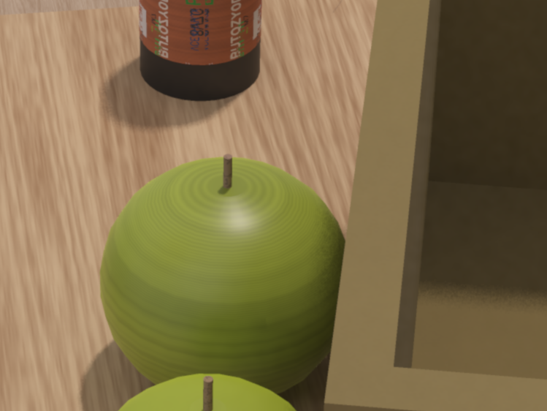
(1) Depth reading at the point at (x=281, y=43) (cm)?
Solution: 89.4
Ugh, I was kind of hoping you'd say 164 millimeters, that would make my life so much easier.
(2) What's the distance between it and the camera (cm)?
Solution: 89.4
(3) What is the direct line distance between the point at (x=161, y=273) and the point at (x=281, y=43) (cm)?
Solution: 21.7
